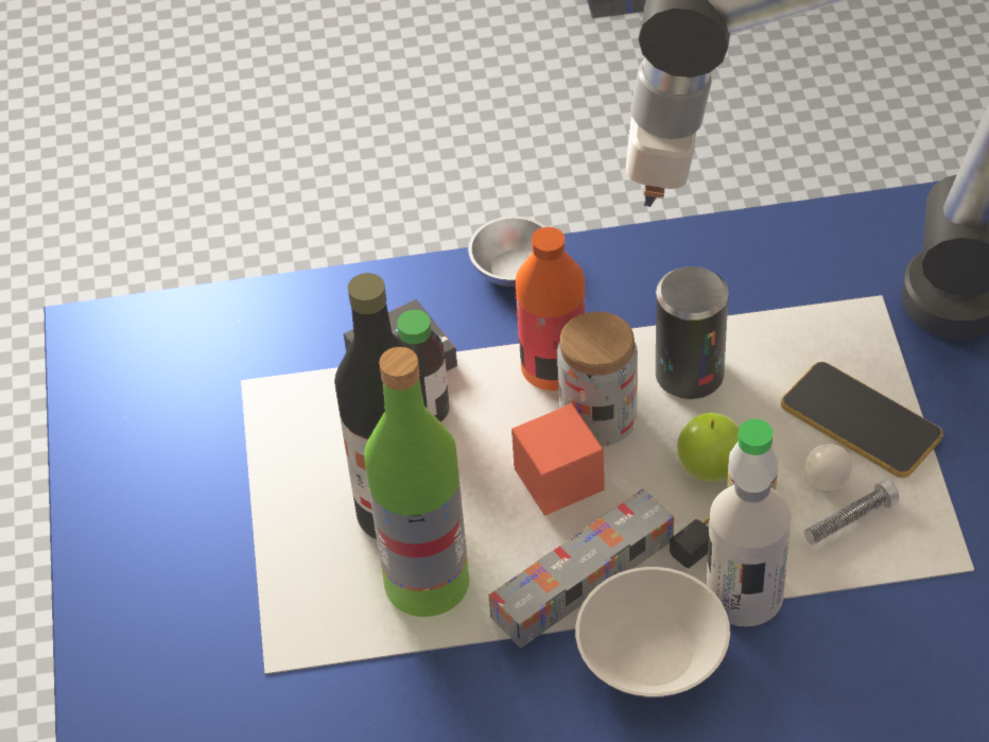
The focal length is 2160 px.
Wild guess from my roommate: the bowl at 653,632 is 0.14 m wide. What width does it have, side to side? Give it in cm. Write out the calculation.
Depth ≈ 185.3 cm
Opposite edges: (576, 632), (729, 632)
Span in the image = 729 − 576 = 153 px
Physical span = depth × span in the image / focal length = 185.3 × 153 / 2160 = 13.1 cm
